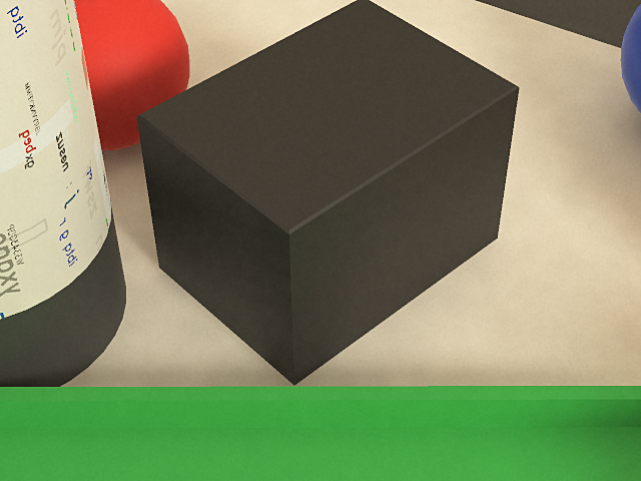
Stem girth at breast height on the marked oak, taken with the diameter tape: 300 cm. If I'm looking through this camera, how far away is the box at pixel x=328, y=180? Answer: 33.8 cm
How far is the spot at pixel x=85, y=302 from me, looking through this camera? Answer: 36.2 cm
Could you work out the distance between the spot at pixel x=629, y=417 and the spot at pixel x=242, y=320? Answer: 12.6 cm
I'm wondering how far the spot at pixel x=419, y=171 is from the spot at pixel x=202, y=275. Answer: 8.2 cm
